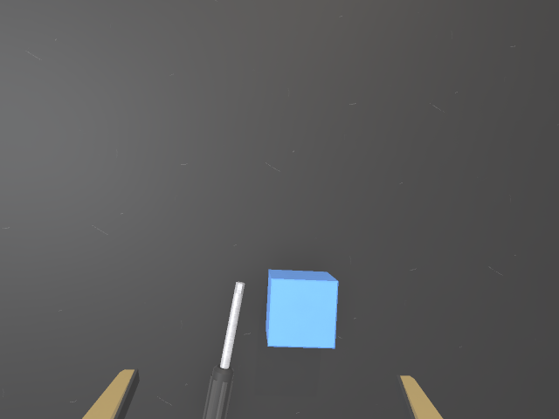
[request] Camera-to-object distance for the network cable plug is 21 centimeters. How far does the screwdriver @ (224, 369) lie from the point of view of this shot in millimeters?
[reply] approximately 390 mm
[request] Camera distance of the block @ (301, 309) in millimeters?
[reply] approximately 354 mm
